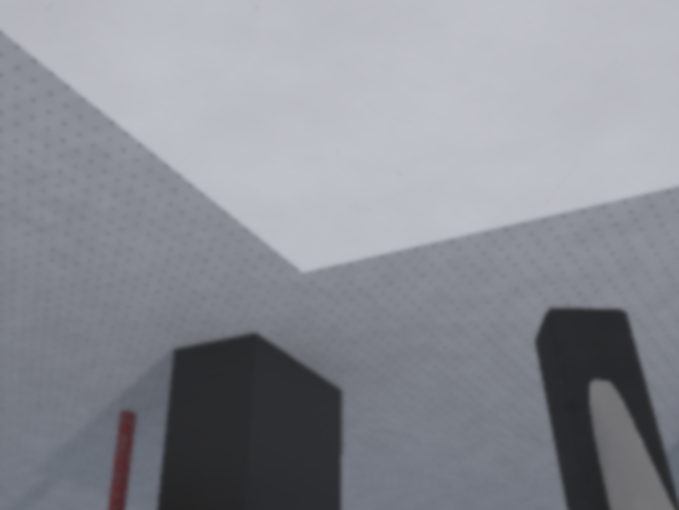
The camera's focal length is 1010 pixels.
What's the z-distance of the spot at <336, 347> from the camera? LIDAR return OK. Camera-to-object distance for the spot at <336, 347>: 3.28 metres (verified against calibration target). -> 3.28 metres, going by the figure you gave.
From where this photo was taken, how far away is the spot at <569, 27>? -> That's 0.471 metres.
